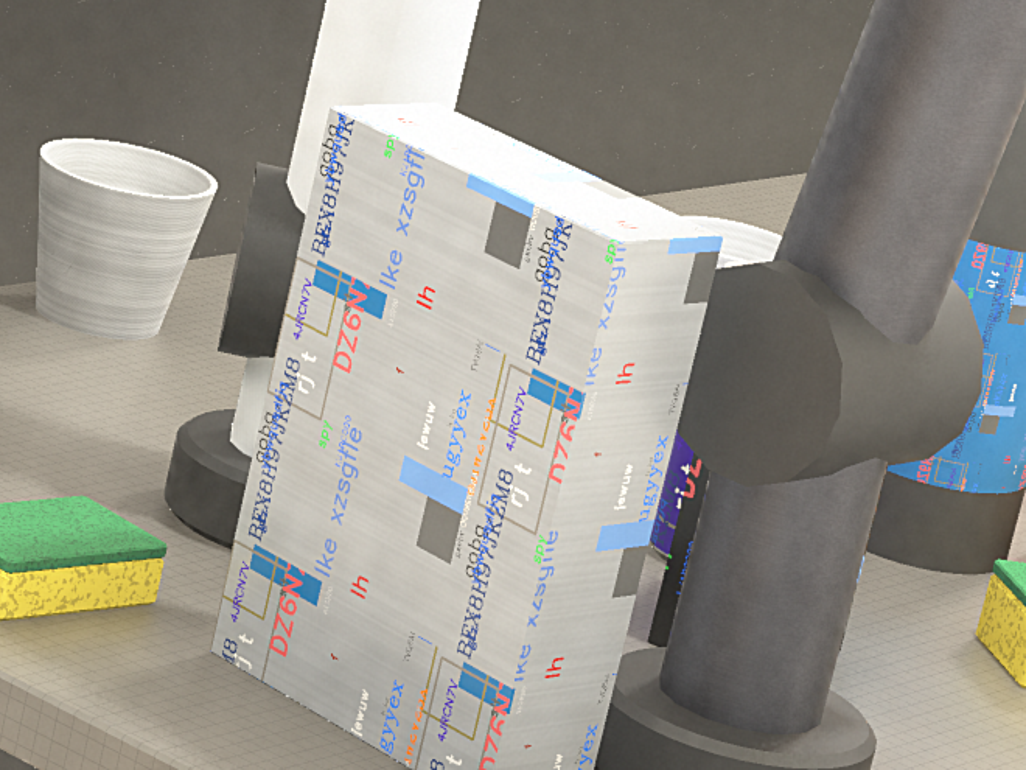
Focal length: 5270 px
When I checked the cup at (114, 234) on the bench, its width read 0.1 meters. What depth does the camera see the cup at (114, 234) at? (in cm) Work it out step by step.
Physical size = 10.0 cm, as given
Endpoints: (40, 225), (189, 255)
Size in pixels = sqrt((189 - 40)^2 + (255 - 225)^2) = 152 px
Depth = focal length * physical size / size in pixels = 5270 * 10.0 / 152 = 346.7 cm
